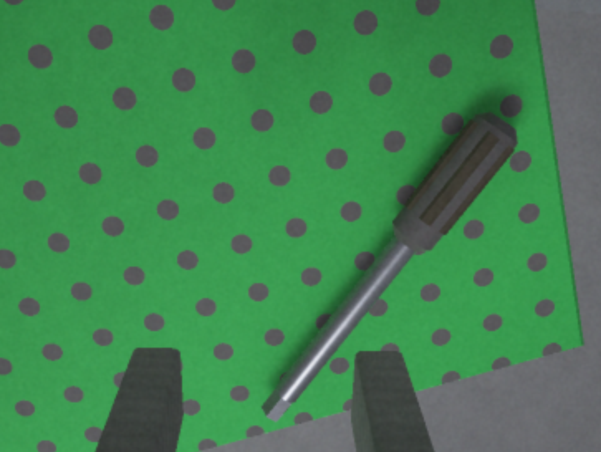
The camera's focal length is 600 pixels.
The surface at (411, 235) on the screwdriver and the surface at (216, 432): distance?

109 millimetres.

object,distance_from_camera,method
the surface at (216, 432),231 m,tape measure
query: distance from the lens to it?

It looks closer to 231 millimetres, so I'd double-check that 231 m.

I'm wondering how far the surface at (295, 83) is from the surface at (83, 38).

64 millimetres.

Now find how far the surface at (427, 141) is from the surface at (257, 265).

70 millimetres.

